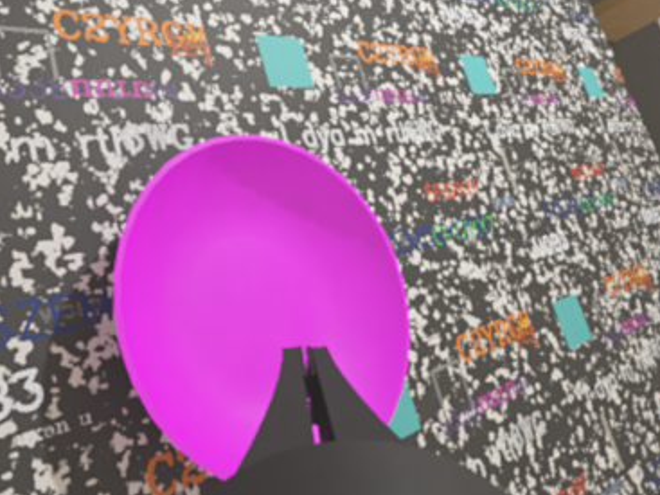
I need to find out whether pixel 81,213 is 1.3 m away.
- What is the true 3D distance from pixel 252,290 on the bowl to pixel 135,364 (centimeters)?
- Somewhere around 9.4 cm.
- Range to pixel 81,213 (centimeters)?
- Around 27.8 cm.
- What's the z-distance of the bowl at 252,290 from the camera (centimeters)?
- Close to 32.8 cm.
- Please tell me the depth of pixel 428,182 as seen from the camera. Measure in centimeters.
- 46.5 cm, roughly.
